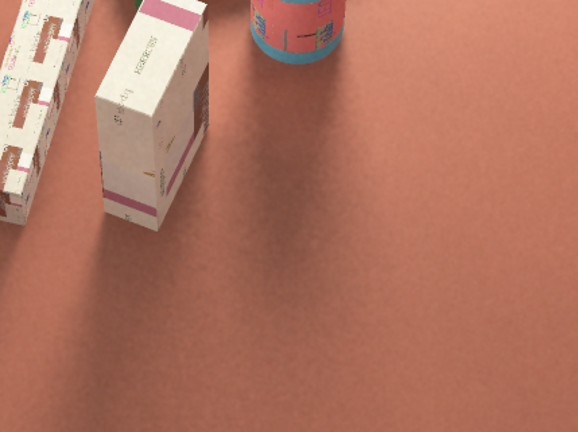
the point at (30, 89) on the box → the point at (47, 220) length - 9 centimetres
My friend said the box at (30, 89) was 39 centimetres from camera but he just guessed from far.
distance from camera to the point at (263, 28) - 192 centimetres
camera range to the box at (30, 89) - 188 centimetres
